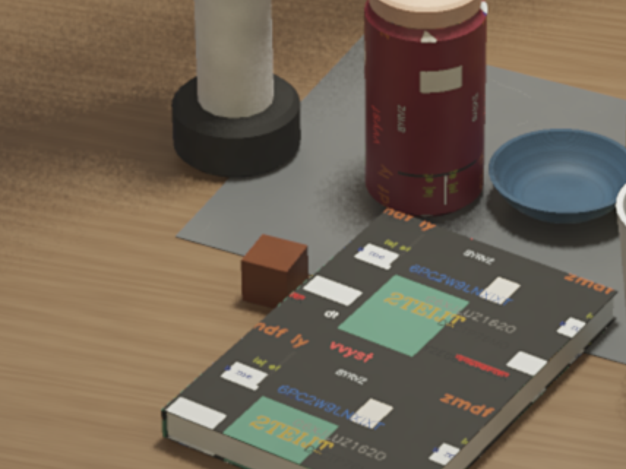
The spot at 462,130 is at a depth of 6.6 feet.
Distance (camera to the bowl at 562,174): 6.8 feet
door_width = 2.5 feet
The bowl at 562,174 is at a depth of 6.8 feet.
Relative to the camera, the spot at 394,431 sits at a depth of 6.1 feet.
